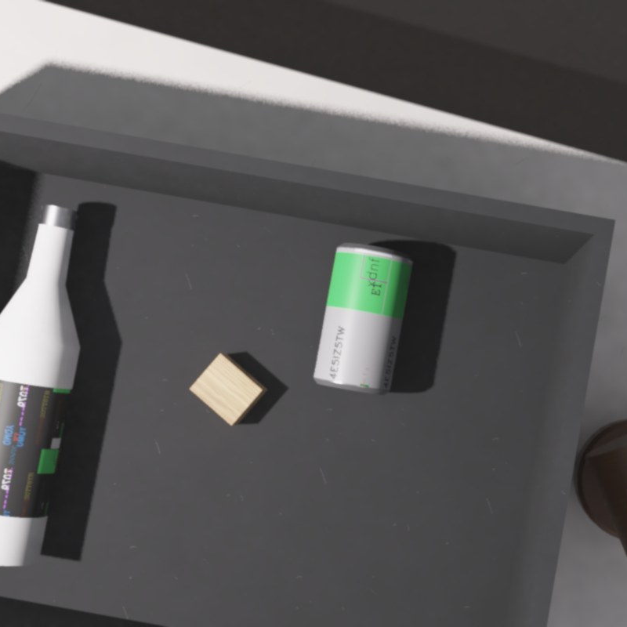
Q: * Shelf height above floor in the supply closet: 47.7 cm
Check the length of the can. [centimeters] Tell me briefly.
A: It measures roughly 12.1 cm.
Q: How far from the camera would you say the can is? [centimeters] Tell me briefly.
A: Its depth is about 100 cm.
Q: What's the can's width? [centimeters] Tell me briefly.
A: It's about 6.3 cm across.
